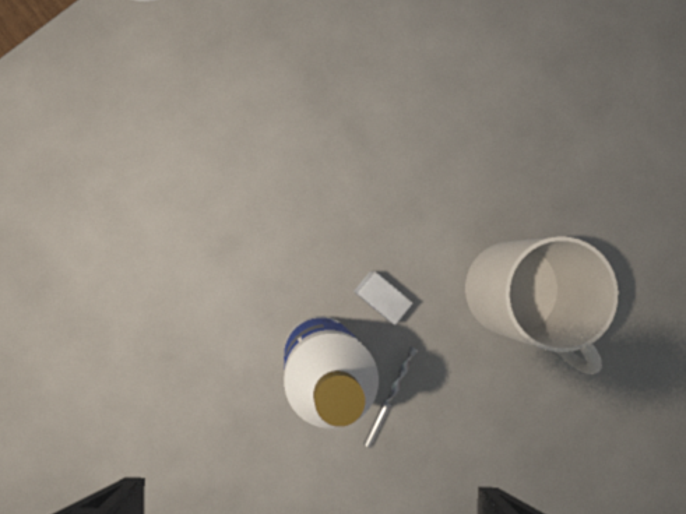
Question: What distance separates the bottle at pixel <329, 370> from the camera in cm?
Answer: 28.3 centimeters.

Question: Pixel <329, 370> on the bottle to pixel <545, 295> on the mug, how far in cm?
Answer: 25.2 centimeters.

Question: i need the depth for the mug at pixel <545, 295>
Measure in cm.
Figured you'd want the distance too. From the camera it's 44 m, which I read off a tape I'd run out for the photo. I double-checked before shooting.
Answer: I think there's been a mix-up: it looks like 43.9 centimeters, not 44 m.

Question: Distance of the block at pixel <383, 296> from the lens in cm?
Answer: 39.5 centimeters.

